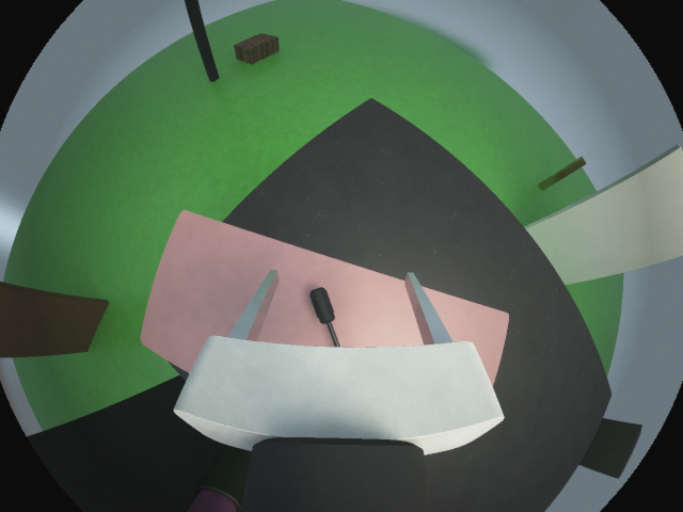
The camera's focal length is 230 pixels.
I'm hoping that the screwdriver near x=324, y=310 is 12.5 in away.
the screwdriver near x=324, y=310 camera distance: 10.9 in
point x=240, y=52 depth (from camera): 59.7 in
